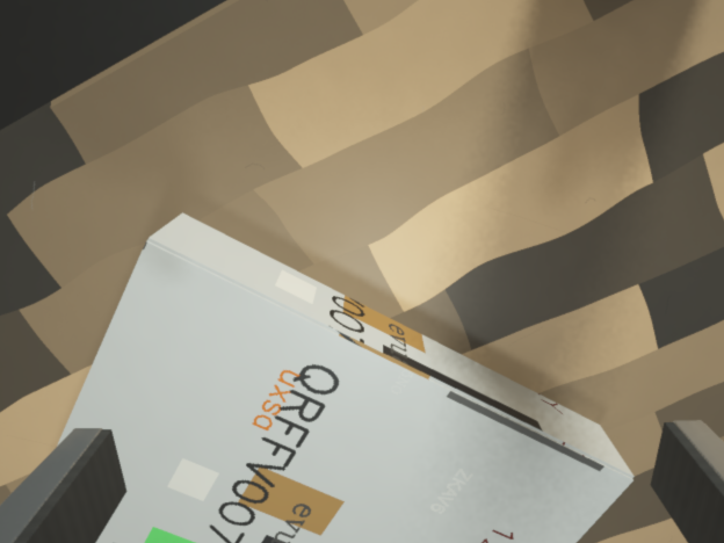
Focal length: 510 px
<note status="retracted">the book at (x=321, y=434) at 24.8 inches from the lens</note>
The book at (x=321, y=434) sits 6.8 inches from the camera.
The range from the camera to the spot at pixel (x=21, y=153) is 6.7 inches.
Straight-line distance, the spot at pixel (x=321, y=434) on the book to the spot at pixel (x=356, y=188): 3.3 inches.
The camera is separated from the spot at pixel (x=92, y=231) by 7.1 inches.
